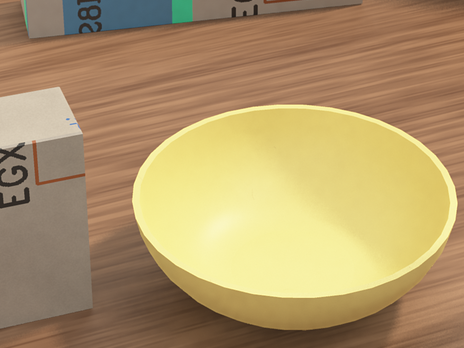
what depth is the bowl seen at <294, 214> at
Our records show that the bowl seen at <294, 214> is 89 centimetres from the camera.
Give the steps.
Distance from the camera = 89.0 cm (as stated)
Answer: 89.0 cm
